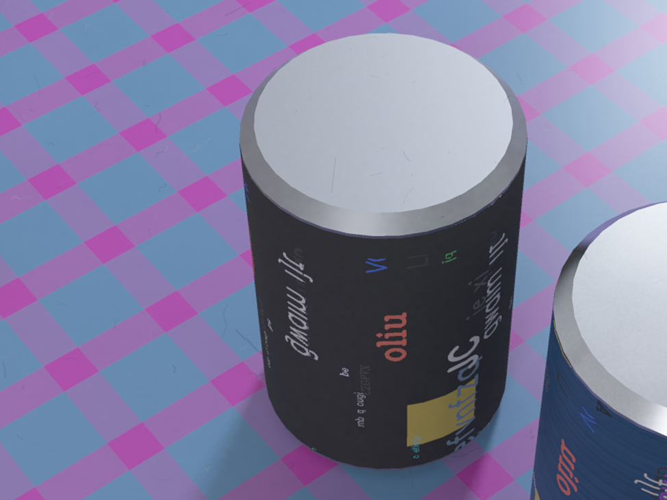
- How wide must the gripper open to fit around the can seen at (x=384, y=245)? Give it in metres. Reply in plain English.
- I'd estimate 0.071 m.
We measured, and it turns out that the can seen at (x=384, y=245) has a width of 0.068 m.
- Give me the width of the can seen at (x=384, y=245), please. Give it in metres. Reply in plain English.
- The stated value is 0.068 m.
